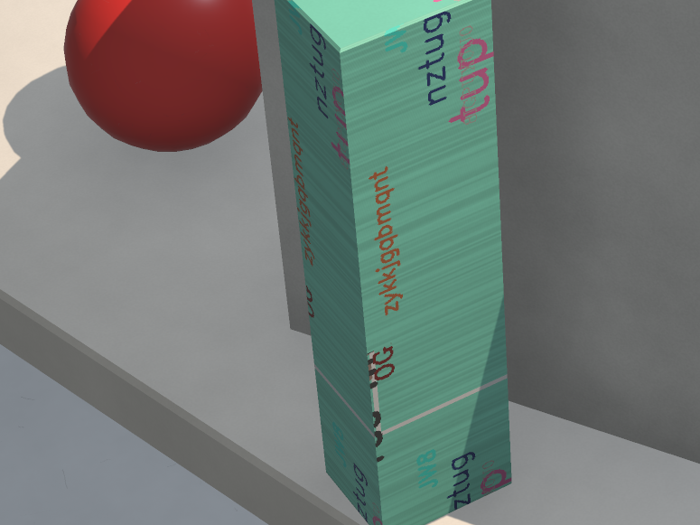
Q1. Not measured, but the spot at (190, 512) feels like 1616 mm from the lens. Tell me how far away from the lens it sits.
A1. 1997 mm

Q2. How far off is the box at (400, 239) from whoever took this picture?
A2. 751 mm

